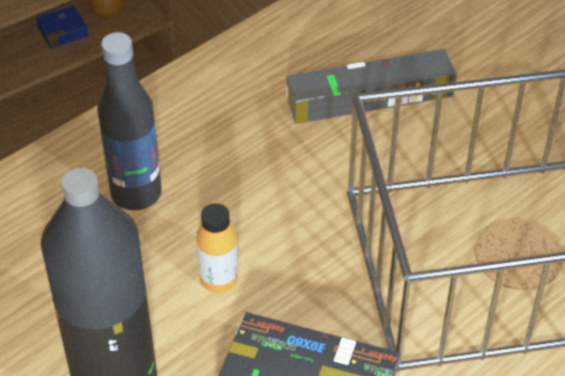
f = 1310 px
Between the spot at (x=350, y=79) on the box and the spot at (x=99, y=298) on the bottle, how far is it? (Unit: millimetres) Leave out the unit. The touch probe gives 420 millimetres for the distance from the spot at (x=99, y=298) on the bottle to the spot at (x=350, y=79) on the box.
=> 420
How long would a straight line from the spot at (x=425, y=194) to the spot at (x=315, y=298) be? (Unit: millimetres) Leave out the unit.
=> 155
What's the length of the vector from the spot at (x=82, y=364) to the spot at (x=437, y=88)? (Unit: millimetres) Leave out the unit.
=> 373
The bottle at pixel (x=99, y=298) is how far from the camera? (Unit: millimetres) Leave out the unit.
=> 923
